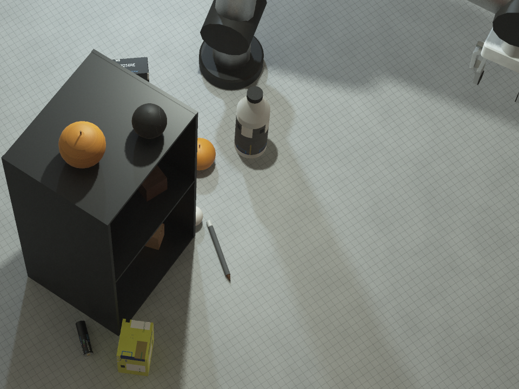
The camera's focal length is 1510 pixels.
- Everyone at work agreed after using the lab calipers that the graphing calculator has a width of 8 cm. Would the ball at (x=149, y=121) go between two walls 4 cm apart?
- No
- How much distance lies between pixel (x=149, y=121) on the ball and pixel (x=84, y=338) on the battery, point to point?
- 55 cm
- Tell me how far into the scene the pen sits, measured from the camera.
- 285 cm
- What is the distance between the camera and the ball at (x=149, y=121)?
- 238 cm
